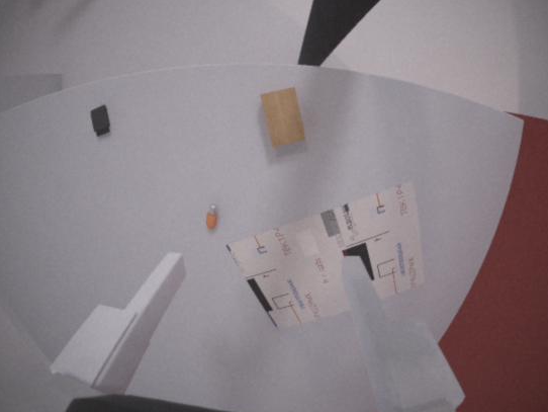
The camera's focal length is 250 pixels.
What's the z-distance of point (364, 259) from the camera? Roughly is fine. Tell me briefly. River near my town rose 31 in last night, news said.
About 15 in.

